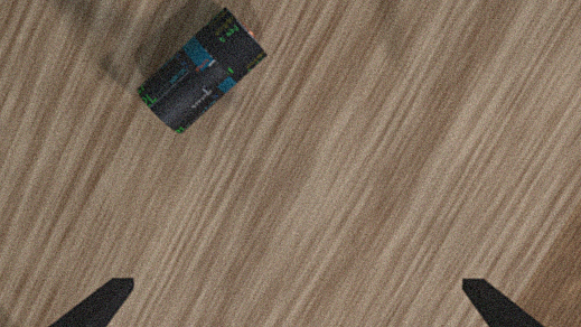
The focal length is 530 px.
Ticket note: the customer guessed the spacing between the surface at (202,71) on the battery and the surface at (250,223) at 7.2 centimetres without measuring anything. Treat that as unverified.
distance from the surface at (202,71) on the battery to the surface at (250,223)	7.9 centimetres
